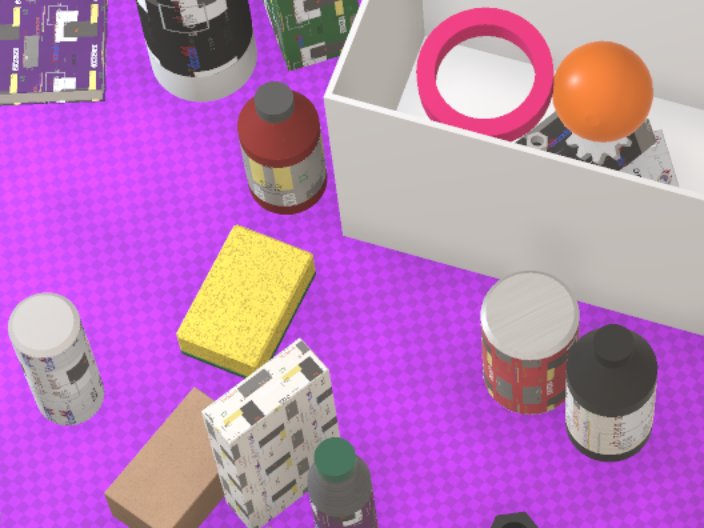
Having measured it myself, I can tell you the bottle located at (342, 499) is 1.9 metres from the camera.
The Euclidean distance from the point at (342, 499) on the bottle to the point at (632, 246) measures 0.28 metres.
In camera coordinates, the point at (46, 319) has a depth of 1.95 metres.
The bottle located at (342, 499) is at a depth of 1.9 metres.
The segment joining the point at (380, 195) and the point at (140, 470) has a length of 0.27 metres.
